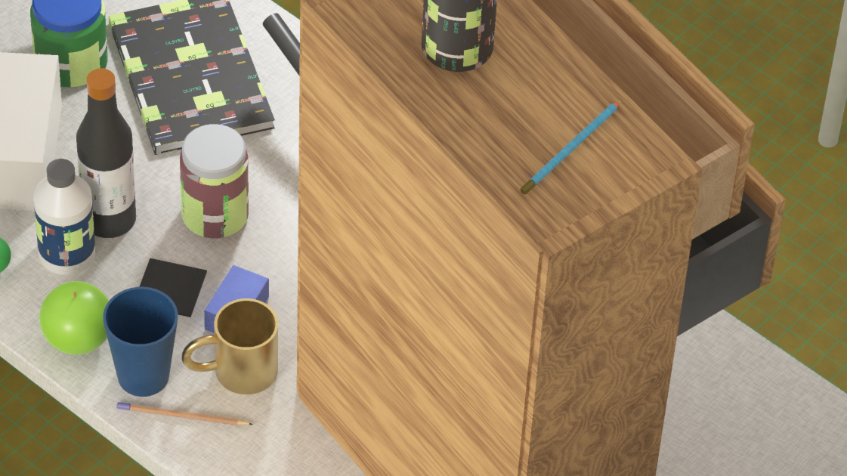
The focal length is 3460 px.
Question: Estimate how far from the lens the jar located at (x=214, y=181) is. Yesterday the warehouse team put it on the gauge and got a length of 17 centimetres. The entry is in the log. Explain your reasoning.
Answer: True size ≈ 17.0 cm (given)
Edges: (214, 124), (214, 237)
Size in the image = 237 − 124 = 113 px
Depth = focal length × true size / size in the image = 3460 × 17.0 / 113 = 520.5 cm
